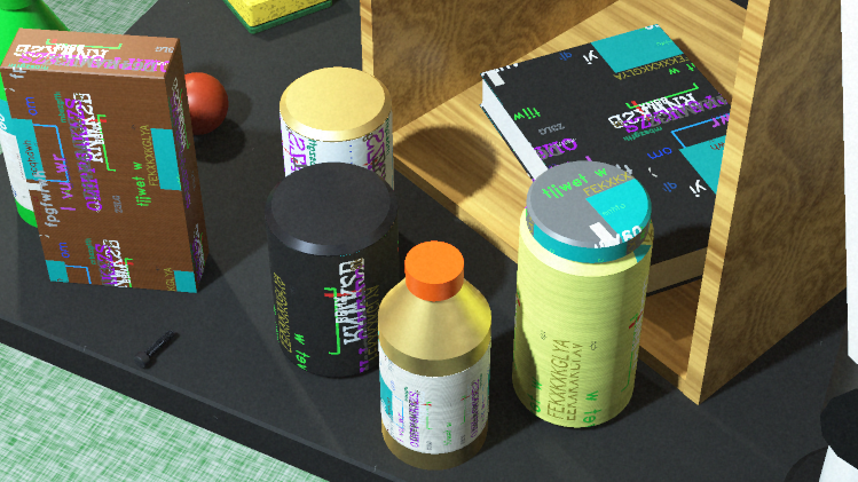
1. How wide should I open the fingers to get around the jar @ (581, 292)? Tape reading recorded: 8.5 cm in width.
8.5 cm
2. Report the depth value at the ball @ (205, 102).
131 cm
